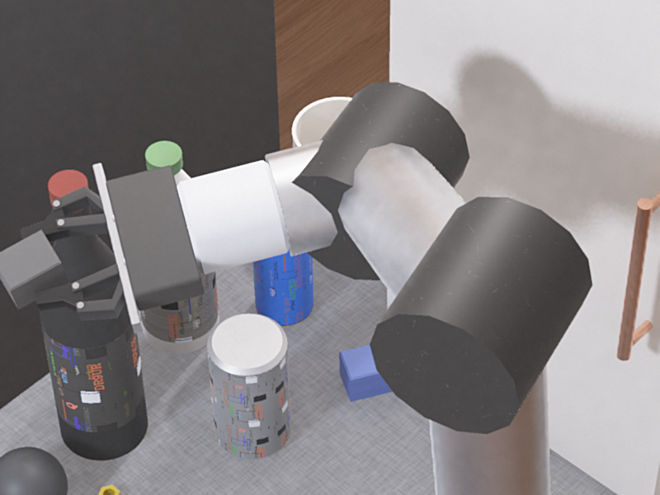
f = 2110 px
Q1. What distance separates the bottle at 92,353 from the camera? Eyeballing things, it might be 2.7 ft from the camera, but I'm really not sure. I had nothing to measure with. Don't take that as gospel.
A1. 5.6 ft

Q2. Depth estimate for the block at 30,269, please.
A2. 4.7 ft

